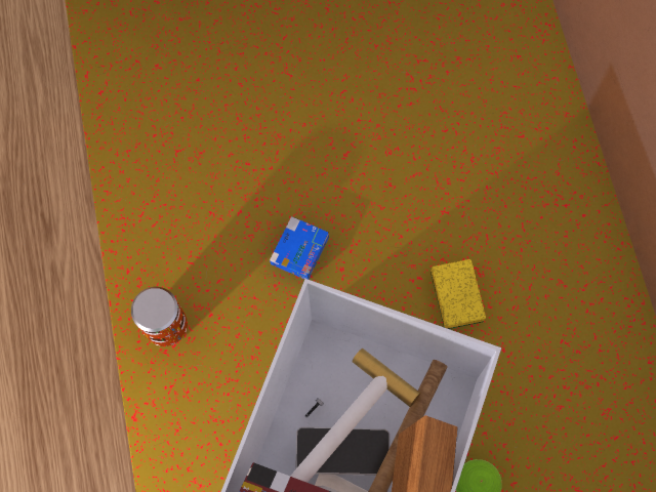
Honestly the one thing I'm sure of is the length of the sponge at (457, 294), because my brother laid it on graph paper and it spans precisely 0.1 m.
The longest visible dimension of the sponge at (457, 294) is 0.1 m.
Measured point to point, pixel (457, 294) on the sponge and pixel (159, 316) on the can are 0.46 m apart.
